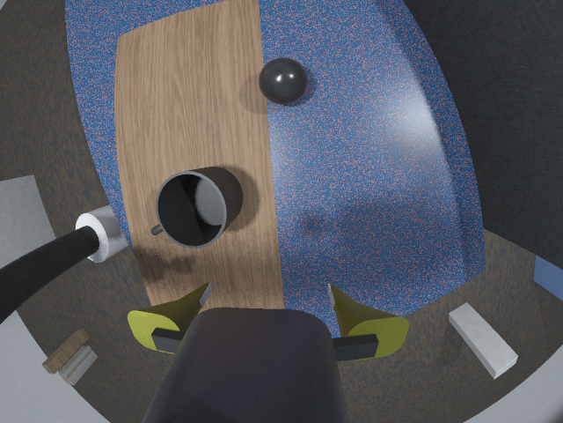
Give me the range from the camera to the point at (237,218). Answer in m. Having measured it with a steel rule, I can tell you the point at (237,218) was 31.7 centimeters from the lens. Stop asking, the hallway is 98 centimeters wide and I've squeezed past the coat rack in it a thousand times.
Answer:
0.317
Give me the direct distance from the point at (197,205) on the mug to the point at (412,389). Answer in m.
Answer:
2.525
